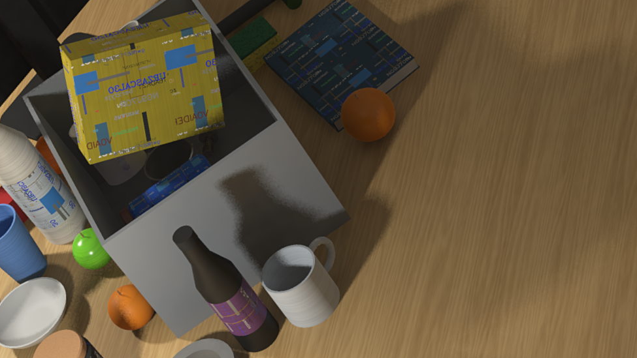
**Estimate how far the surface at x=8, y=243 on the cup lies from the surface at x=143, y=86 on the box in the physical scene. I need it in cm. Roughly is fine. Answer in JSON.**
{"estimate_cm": 35}

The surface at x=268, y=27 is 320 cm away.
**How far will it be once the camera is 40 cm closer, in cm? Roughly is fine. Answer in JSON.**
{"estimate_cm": 280}

